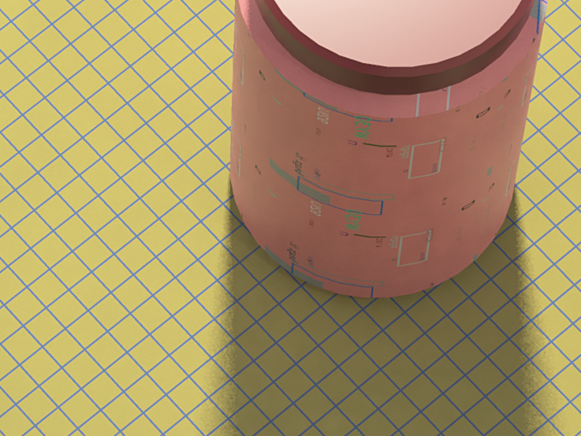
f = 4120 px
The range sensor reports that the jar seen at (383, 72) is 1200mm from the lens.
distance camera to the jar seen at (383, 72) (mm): 1200
